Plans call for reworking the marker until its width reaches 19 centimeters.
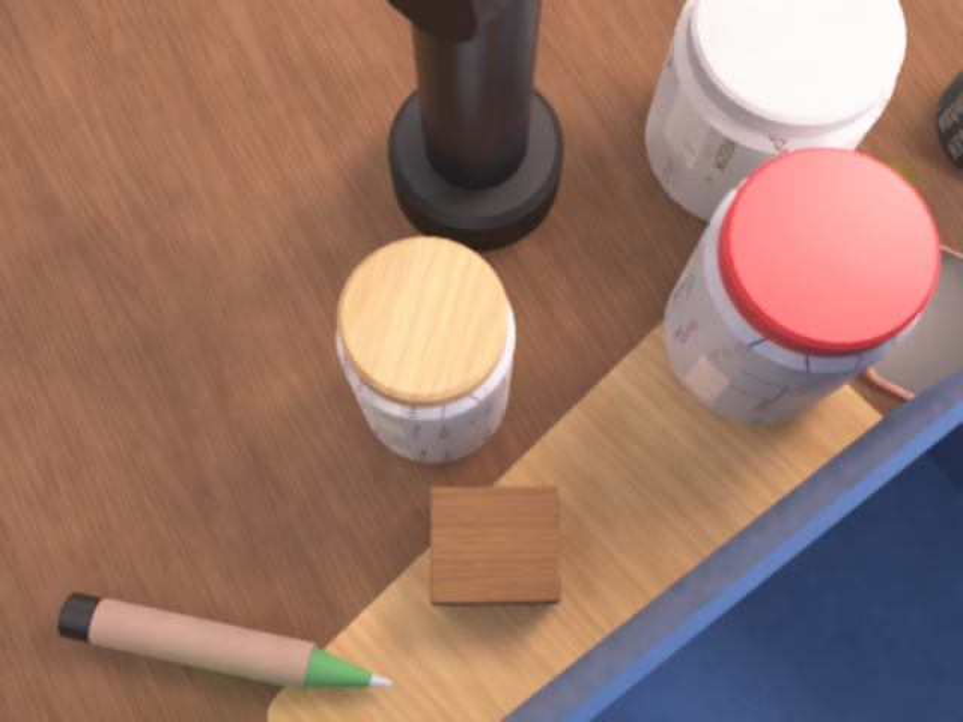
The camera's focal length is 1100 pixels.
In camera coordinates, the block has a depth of 43 centimeters.
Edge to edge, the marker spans 2 centimeters.
